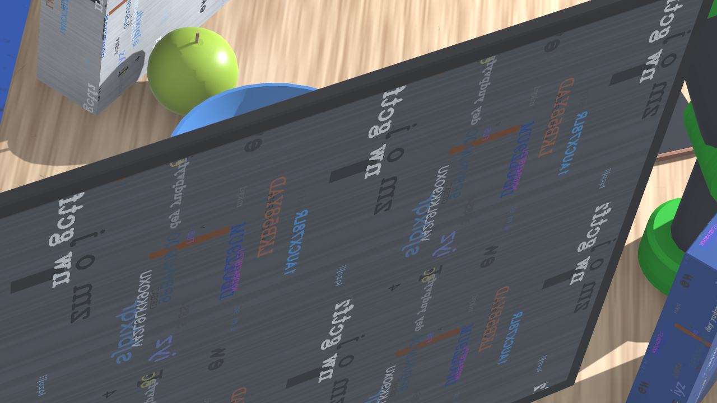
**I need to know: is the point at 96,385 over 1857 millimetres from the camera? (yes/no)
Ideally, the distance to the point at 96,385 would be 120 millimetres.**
no

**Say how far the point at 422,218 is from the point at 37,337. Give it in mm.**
229 millimetres

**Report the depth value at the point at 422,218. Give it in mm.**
1264 millimetres

